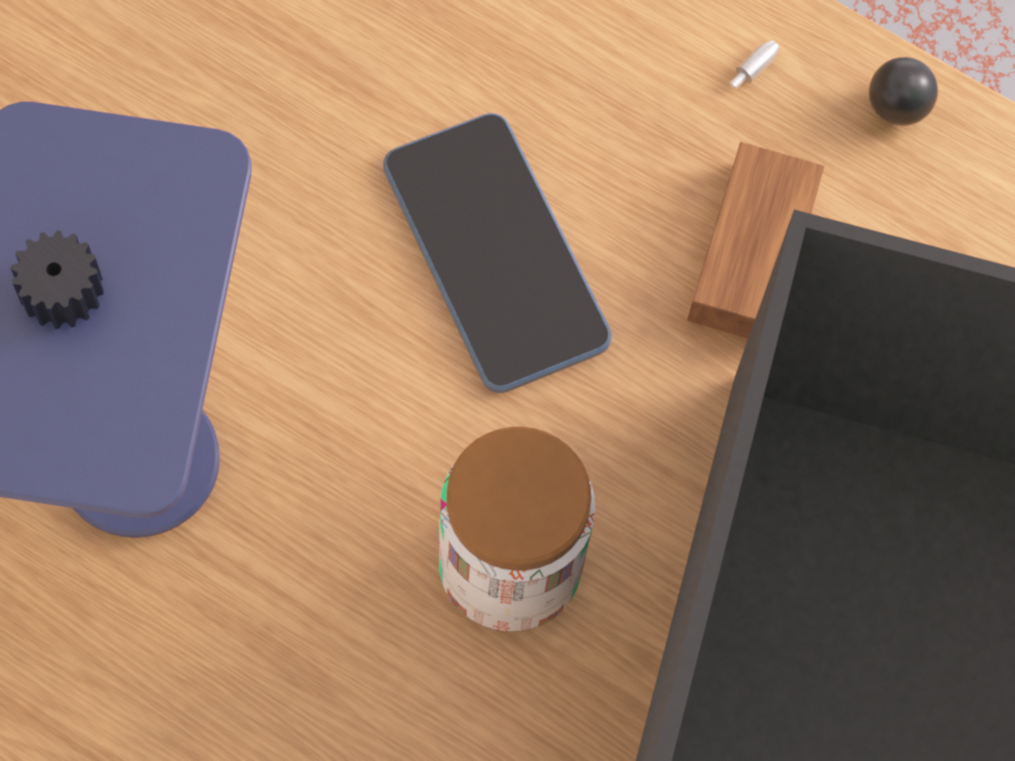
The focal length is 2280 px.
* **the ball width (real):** 3.9 centimetres
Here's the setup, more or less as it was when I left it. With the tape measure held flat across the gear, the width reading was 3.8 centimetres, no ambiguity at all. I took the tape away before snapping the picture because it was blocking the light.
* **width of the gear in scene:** 3.8 centimetres
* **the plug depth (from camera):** 134.7 centimetres
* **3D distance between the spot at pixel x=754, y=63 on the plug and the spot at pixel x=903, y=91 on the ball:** 9.1 centimetres
